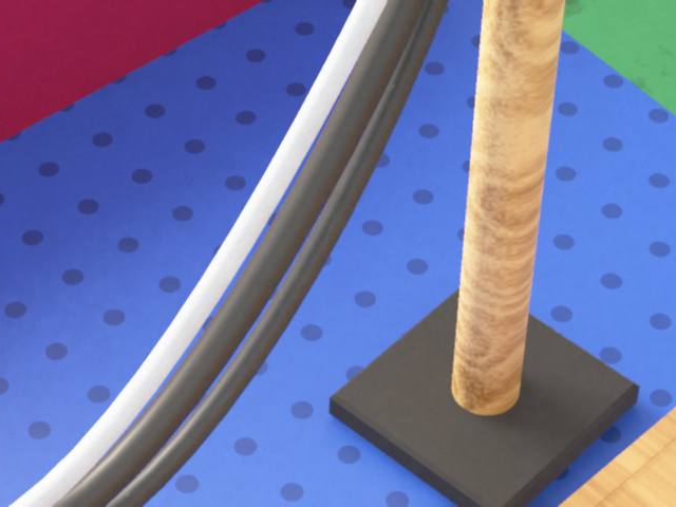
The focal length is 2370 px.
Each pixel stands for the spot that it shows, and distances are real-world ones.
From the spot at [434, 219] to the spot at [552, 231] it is 56 mm.
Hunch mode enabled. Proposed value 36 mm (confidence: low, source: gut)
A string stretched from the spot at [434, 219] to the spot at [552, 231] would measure 56 mm.
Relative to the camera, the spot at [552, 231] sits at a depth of 1121 mm.
